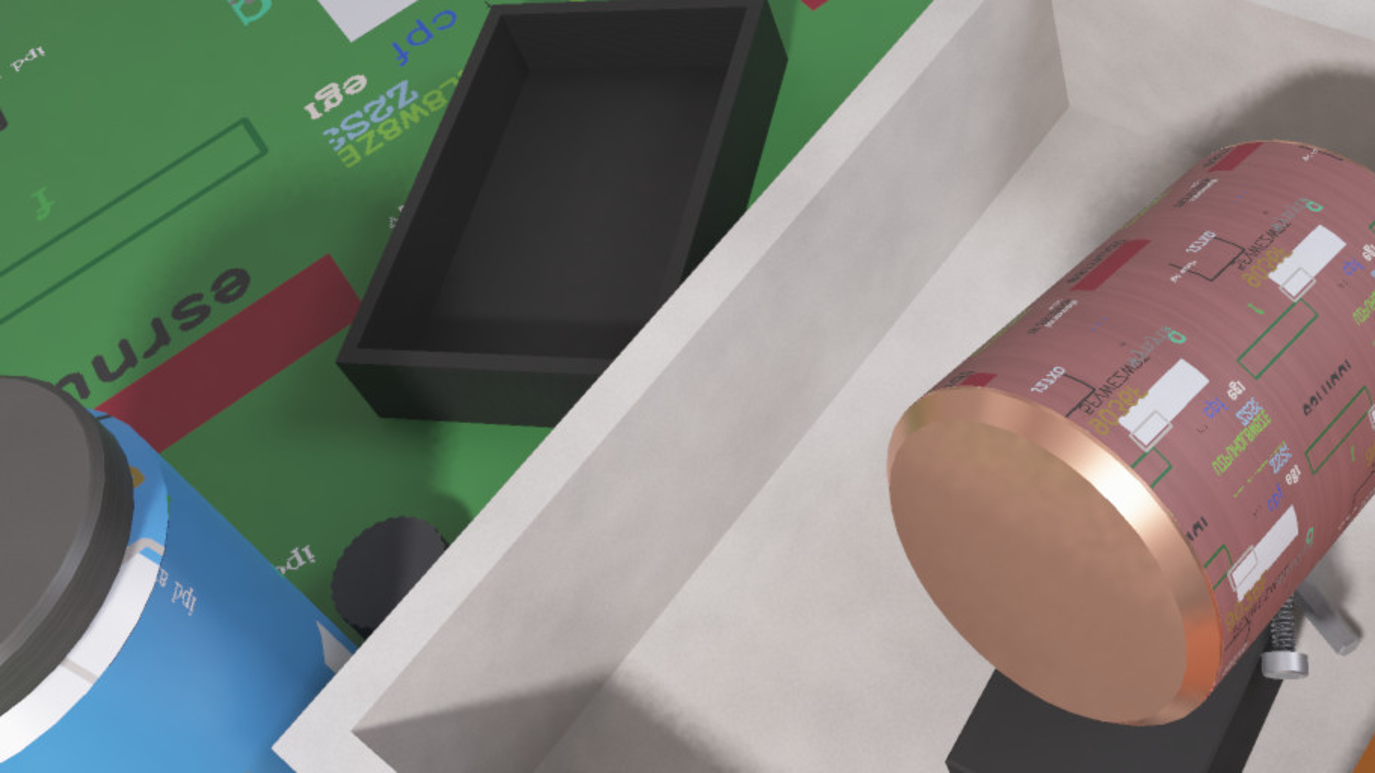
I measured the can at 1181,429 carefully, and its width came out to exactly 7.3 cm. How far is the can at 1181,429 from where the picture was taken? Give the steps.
Actual span ~ 7.3 cm (your figure)
Edges: (1037, 297), (1333, 541)
Span in pixels = sqrt((1333 - 1037)**2 + (541 - 297)**2) = 384 px
Focal length ~ 1620 px
Depth = focal length * actual span / span in pixels = 1620 * 7.3 / 384 = 30.8 cm
